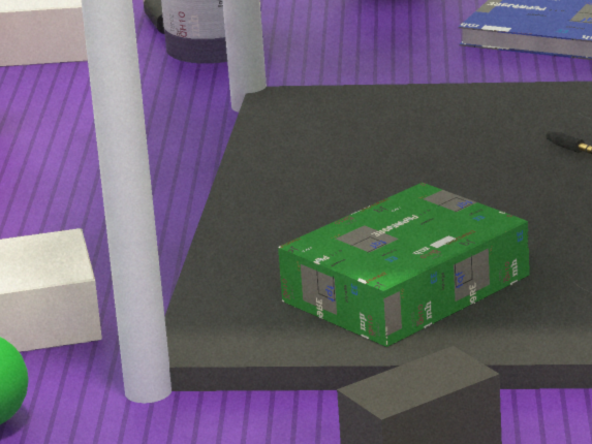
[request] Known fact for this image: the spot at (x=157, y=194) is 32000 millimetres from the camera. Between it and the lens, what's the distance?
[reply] I think there's been a mix-up: it looks like 1184 millimetres, not 32000 millimetres.
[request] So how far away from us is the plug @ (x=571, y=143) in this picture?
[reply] 1166 millimetres
